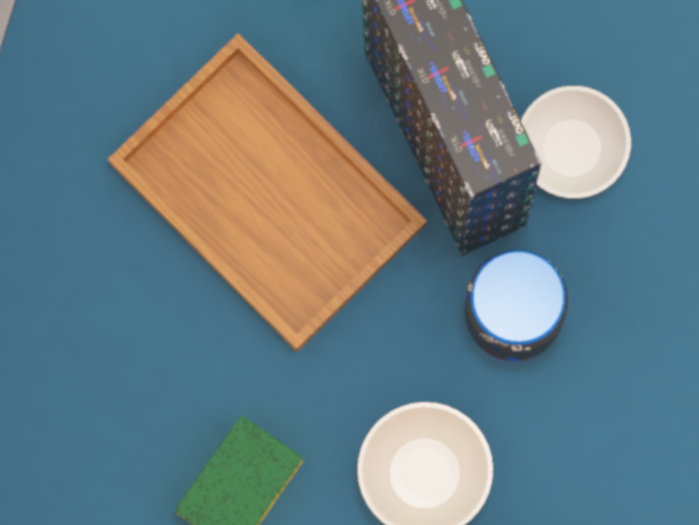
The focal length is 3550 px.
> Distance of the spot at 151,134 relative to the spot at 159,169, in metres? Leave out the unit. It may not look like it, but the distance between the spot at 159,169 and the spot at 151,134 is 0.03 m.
0.03
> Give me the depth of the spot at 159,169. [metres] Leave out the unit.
2.81
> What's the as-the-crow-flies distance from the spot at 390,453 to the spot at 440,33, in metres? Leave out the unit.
0.4
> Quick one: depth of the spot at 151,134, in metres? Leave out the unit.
2.8
